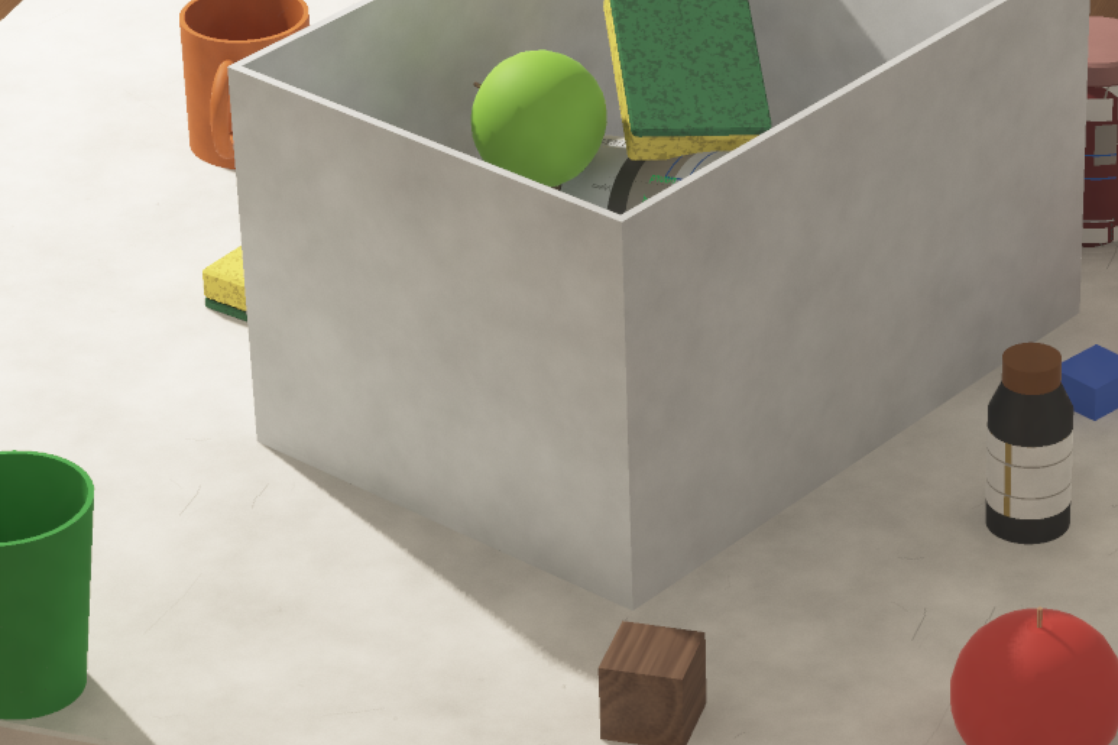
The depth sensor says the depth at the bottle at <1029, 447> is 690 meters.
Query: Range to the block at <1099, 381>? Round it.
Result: Roughly 2.4 meters
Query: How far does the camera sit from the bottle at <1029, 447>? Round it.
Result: About 2.3 meters, going by the photo. Is 690 meters a typo?
